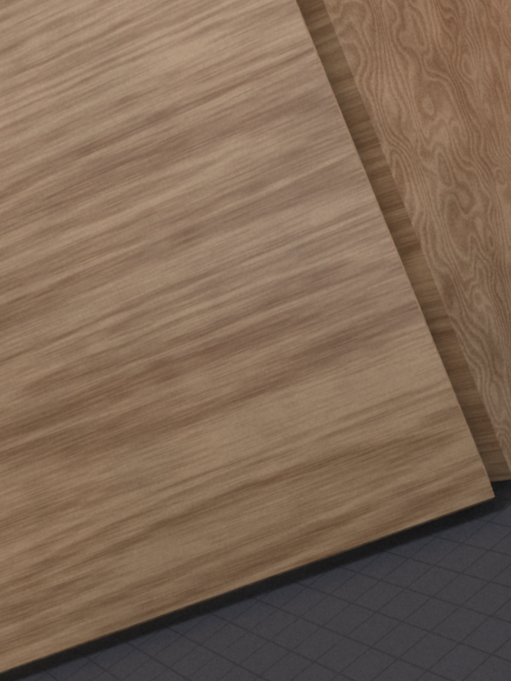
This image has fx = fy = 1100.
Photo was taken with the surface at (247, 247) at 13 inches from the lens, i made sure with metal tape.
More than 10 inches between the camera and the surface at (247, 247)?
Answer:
Yes
